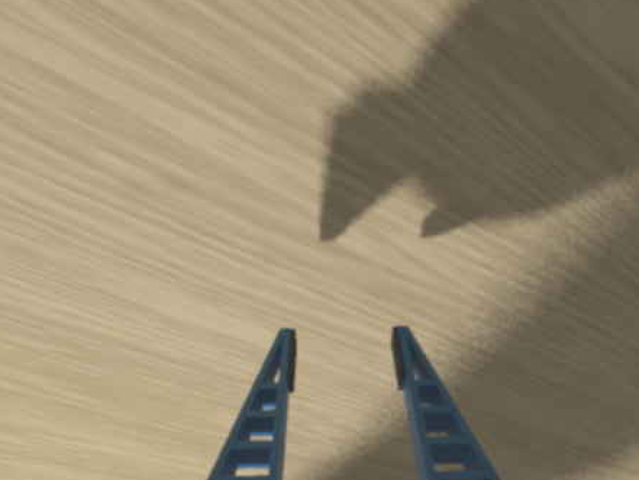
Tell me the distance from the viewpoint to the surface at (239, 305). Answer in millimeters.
198 millimetres
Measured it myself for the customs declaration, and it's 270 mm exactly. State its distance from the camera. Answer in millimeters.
270 millimetres
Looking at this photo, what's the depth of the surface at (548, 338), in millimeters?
292 millimetres
